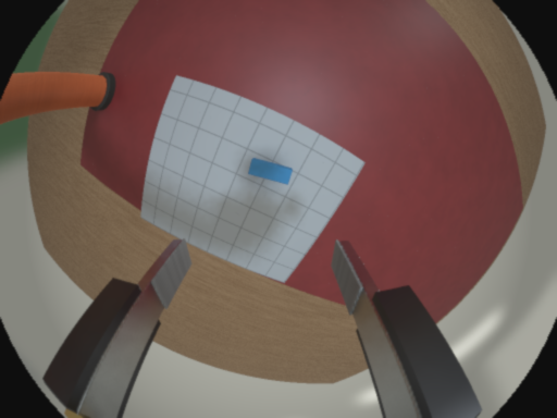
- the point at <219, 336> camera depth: 217 centimeters
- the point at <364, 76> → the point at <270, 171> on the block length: 23 centimeters
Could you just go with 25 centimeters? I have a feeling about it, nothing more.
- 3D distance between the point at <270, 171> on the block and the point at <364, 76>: 23 centimeters
